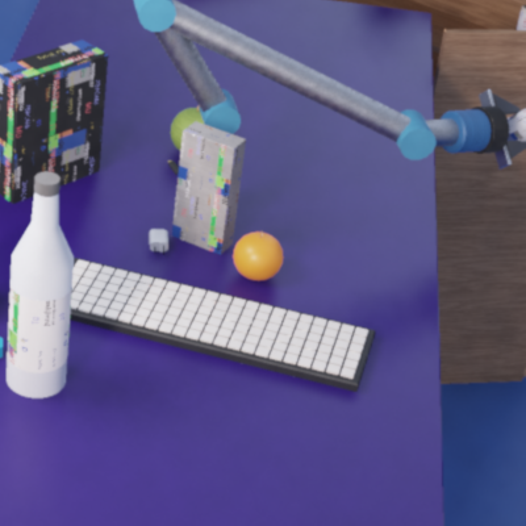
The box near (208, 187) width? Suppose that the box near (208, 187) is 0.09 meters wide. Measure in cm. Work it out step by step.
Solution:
Physical size = 9.0 cm (your figure)
Answer: 9.0 cm
